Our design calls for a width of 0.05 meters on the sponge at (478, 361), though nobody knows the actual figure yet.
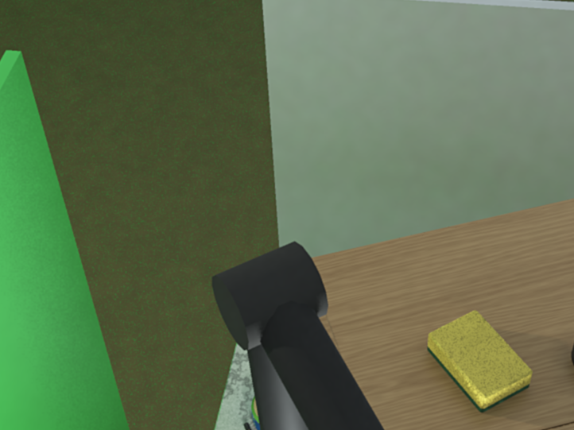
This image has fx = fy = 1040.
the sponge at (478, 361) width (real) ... 0.065 meters.
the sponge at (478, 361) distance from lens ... 1.005 meters.
